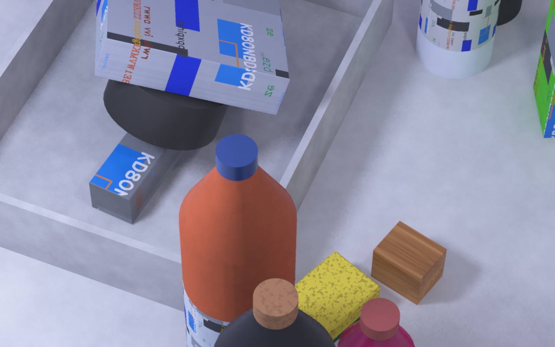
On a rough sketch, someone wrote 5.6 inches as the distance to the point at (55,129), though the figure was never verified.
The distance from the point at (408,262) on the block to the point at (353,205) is 4.4 inches.
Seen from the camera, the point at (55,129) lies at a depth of 60.3 inches.
